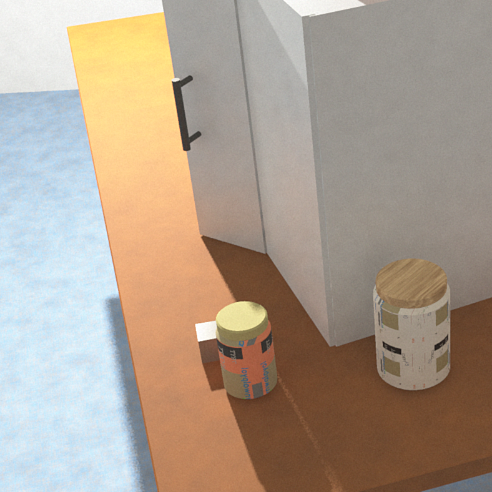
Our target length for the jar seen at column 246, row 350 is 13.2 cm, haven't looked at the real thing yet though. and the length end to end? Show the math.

Depth ≈ 122.5 cm
Edges: (238, 302), (254, 398)
Size in the image = √((254 − 238)² + (398 − 302)²) = 97 px
Focal length ≈ 1040 px
Physical size = depth × size in the image / focal length = 122.5 × 97 / 1040 = 11.4 cm
